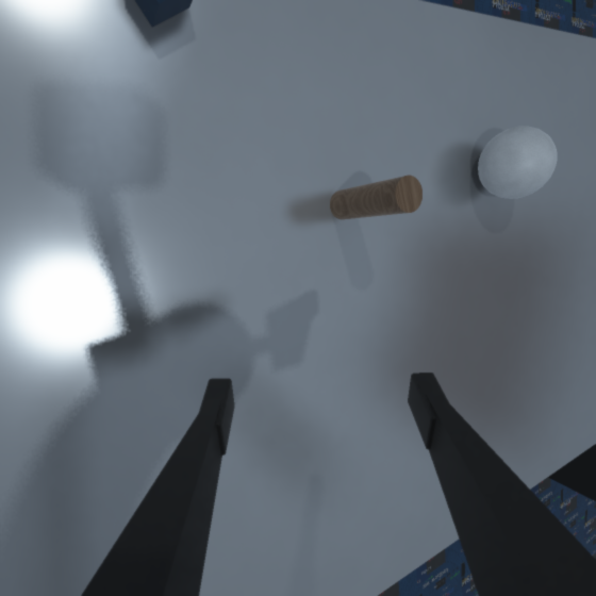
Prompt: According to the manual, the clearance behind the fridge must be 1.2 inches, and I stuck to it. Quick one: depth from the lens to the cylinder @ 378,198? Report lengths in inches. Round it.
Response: ~10 inches

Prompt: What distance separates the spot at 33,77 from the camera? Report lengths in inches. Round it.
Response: ~8 inches

